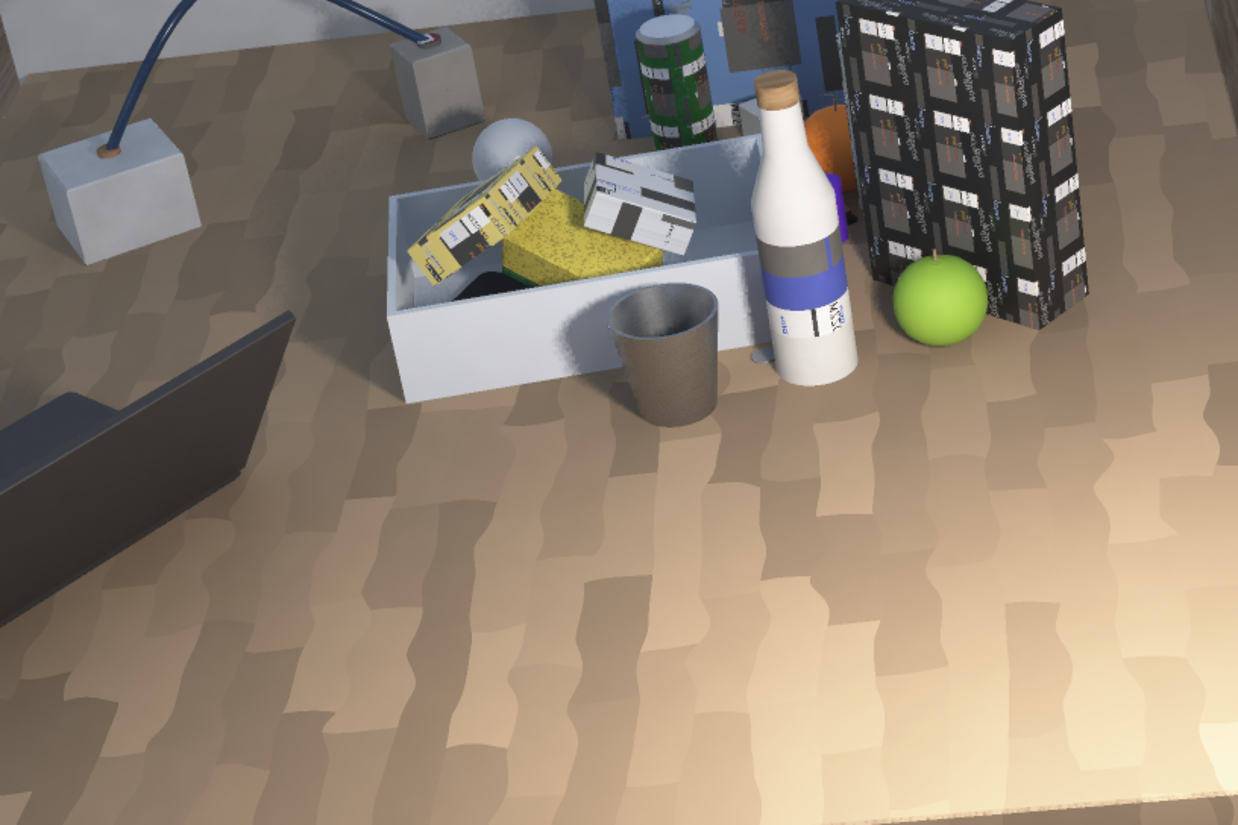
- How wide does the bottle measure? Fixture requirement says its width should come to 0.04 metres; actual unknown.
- 0.06 metres
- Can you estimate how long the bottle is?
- 0.24 metres
